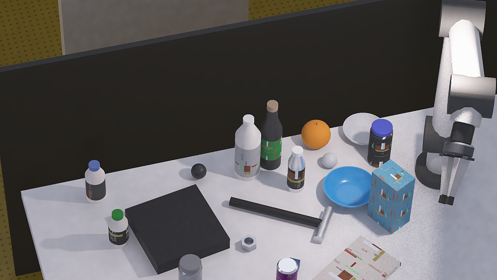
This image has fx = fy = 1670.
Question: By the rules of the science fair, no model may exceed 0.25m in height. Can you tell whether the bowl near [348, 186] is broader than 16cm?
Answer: no

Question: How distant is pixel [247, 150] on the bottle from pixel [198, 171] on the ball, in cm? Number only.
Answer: 16

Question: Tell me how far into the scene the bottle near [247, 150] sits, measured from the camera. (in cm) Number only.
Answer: 448

